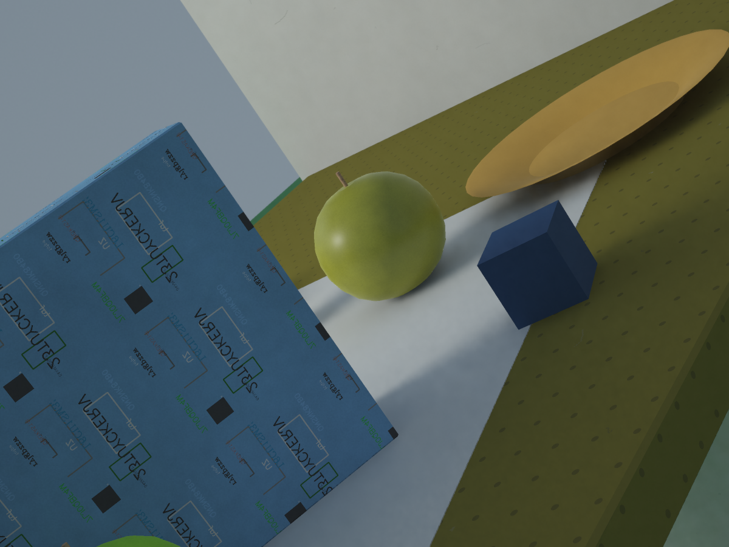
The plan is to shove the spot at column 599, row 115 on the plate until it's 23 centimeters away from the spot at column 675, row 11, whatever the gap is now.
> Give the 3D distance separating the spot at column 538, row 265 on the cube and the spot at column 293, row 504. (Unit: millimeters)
158
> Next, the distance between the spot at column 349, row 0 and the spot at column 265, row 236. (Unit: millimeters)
258
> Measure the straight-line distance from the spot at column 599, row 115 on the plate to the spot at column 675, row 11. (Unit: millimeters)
225
